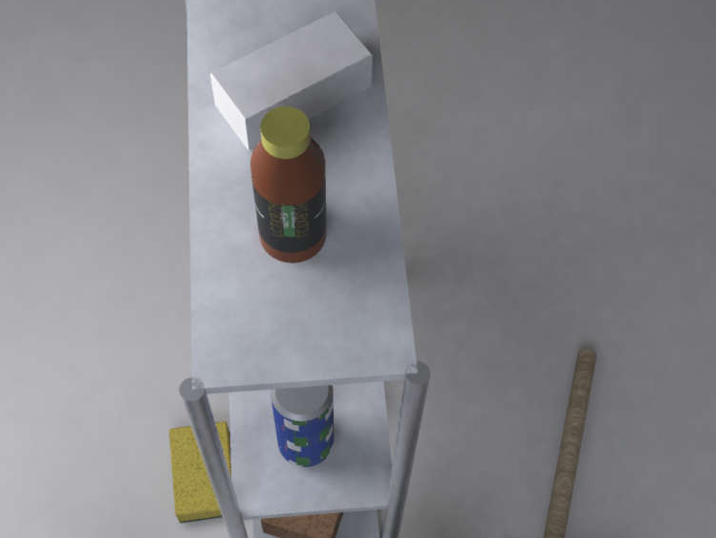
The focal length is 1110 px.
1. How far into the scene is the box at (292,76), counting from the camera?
80.6 cm
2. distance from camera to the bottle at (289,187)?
69.5 cm
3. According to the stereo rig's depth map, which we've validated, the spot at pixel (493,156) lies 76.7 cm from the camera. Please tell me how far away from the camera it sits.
76.7 cm
